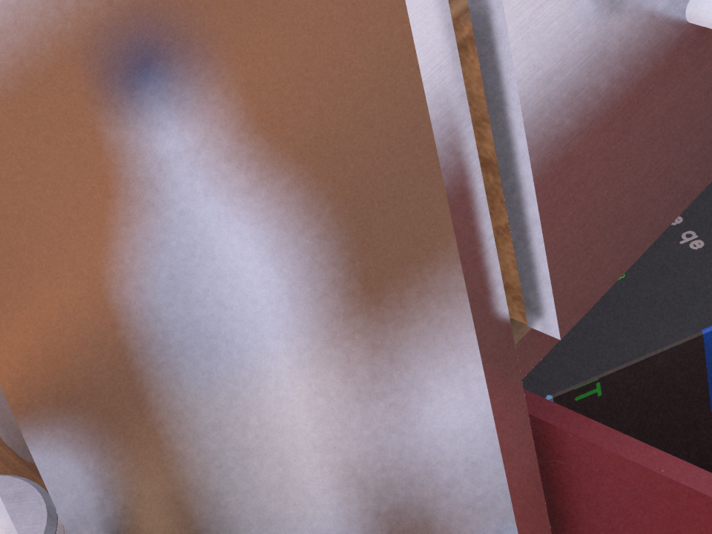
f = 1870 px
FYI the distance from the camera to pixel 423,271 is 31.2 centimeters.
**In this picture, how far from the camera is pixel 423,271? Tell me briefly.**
Relative to the camera, pixel 423,271 sits at a depth of 31.2 centimeters.

